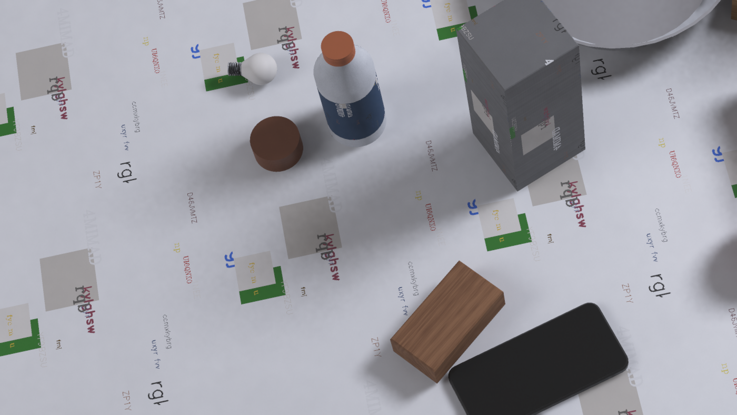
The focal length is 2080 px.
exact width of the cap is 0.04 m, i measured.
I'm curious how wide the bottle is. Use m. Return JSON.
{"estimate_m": 0.05}

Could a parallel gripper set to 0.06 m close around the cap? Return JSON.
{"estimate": true}

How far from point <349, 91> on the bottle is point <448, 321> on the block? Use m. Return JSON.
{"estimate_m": 0.19}

